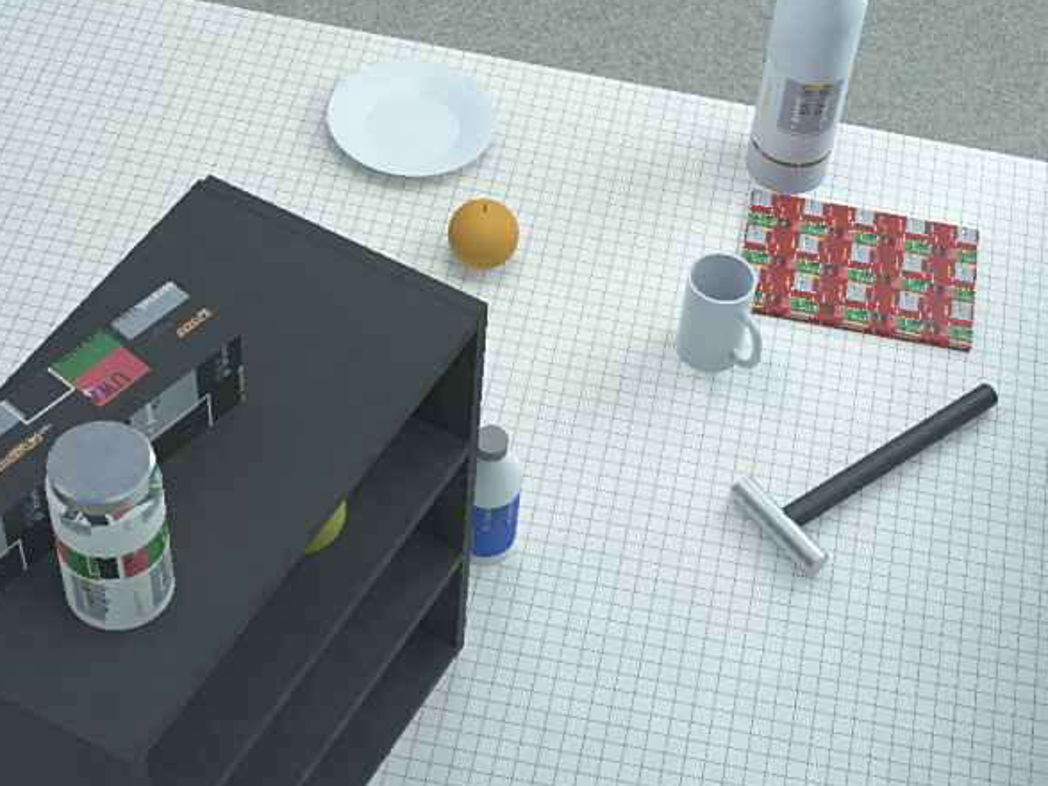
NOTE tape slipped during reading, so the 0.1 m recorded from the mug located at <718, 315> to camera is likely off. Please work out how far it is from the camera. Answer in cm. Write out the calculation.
True span ≈ 11.5 cm
Endpoints: (718, 252), (718, 370)
Apparent span = 370 − 252 = 118 px
Focal length ≈ 2130 px
Distance = focal length × true span / apparent span = 2130 × 11.5 / 118 = 207.6 cm
